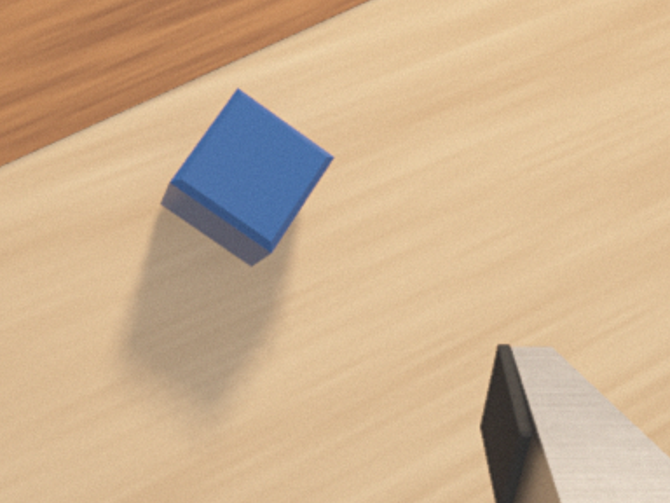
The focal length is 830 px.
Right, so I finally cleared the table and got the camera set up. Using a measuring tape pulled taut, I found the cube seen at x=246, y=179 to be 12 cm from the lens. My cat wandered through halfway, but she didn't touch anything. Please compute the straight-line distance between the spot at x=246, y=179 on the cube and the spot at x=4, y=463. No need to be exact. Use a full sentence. A string stretched from the spot at x=246, y=179 on the cube to the spot at x=4, y=463 would measure 6 cm.
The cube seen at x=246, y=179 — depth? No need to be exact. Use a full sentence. The distance from the camera to the cube seen at x=246, y=179 is 12 cm.
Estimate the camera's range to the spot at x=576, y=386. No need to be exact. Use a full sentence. The depth of the spot at x=576, y=386 is 8 cm.
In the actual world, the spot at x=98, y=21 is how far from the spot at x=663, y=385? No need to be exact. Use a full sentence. The 3D distance between the spot at x=98, y=21 and the spot at x=663, y=385 comes to 12 cm.
